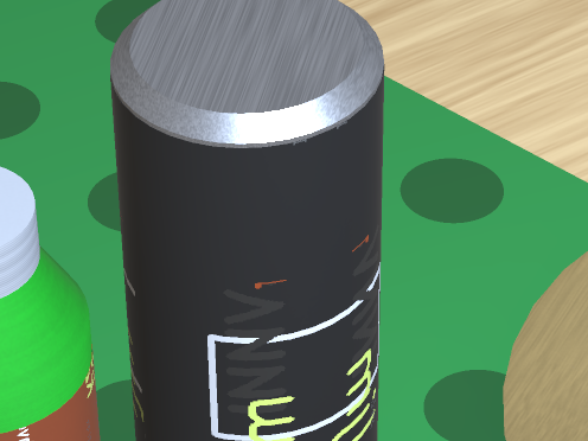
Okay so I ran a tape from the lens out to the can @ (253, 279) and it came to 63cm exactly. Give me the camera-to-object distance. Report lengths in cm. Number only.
63
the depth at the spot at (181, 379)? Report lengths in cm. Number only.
66
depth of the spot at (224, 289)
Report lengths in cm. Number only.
63
